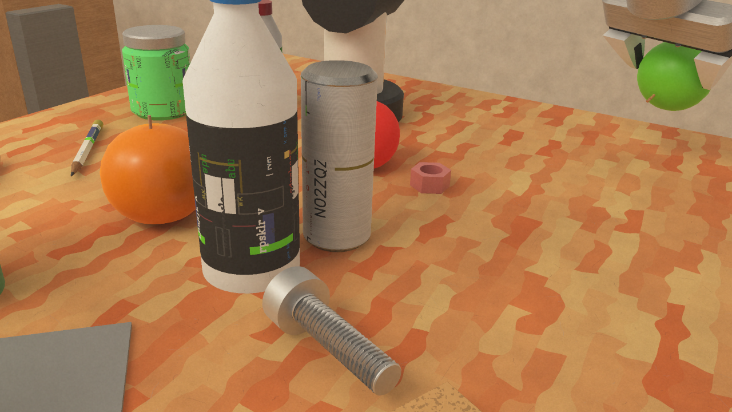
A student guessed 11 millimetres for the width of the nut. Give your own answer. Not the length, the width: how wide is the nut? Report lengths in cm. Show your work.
Distance from the camera ≈ 56.4 cm
Endpoints: (410, 177), (450, 178)
Apparent span = sqrt((450 - 410)^2 + (178 - 177)^2) = 40 px
Focal length ≈ 620 px
Real span = distance from the camera * apparent span / focal length = 56.4 * 40 / 620 = 3.6 cm
